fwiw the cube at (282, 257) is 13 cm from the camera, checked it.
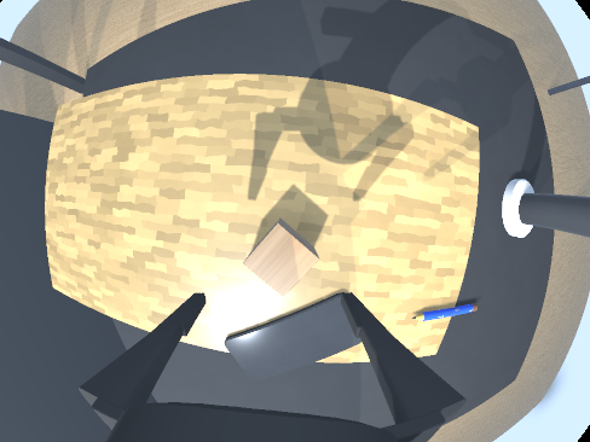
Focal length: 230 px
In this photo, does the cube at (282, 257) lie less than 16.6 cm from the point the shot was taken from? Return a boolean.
true

